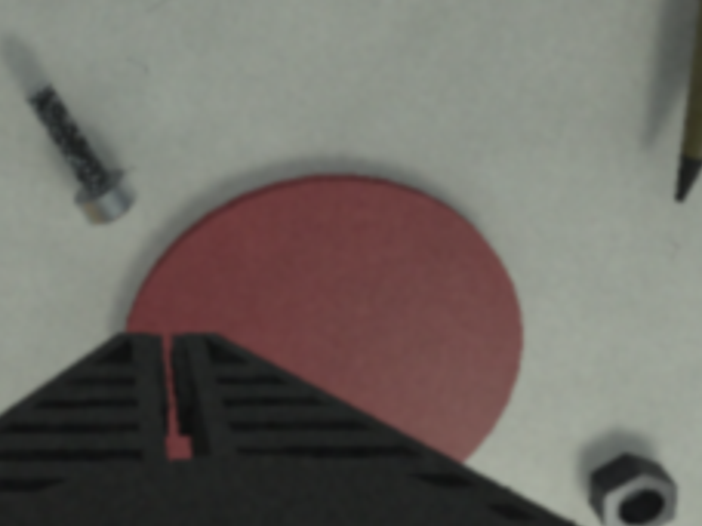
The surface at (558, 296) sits 0.24 metres from the camera.
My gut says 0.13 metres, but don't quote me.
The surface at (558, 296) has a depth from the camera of 0.24 metres.
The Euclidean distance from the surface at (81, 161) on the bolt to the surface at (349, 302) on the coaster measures 0.06 metres.
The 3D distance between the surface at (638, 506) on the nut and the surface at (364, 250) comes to 0.1 metres.
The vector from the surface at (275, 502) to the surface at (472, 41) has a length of 0.16 metres.
